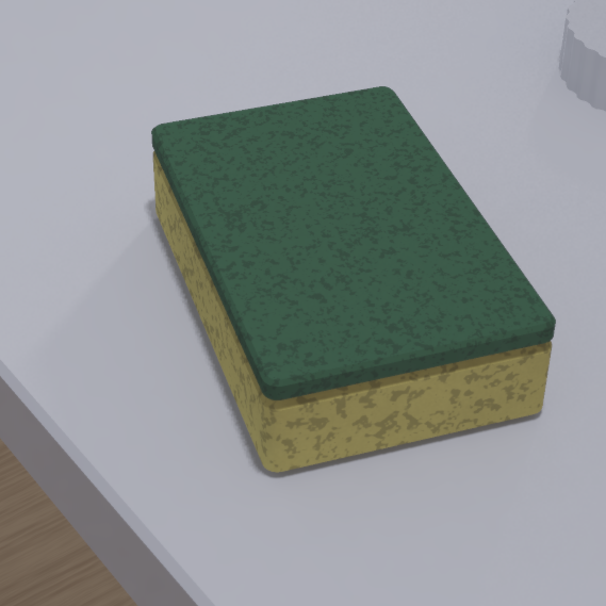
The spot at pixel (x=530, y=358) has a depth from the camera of 34 centimetres.
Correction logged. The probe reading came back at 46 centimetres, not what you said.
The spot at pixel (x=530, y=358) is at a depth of 46 centimetres.
